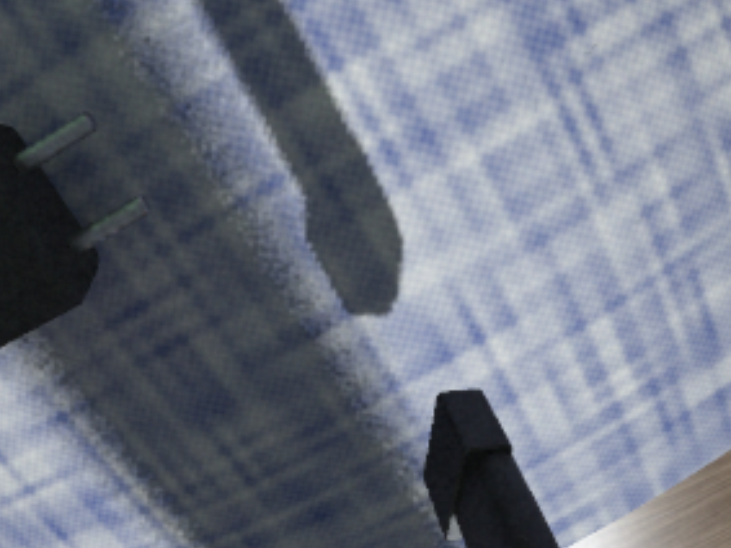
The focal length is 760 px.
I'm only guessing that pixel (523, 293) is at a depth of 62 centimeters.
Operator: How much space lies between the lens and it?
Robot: Approximately 17.3 centimeters.
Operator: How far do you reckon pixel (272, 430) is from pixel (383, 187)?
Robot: About 6.4 centimeters.
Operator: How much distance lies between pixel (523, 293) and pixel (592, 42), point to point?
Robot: Just about 5.7 centimeters.
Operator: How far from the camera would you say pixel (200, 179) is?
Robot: Looks like 15.1 centimeters.
